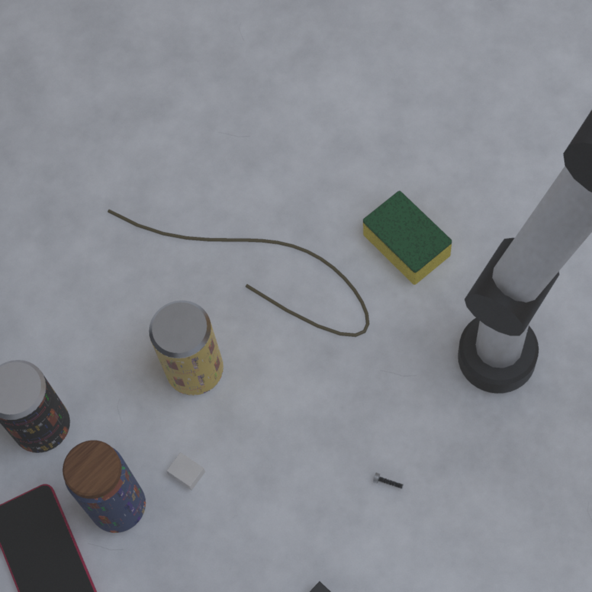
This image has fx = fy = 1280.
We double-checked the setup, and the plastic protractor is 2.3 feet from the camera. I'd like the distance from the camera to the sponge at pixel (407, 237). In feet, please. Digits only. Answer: 4.8
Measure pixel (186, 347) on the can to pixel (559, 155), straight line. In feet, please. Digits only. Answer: 1.7
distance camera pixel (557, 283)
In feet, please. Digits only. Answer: 4.8
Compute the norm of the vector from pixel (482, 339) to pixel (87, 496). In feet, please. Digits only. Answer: 1.4
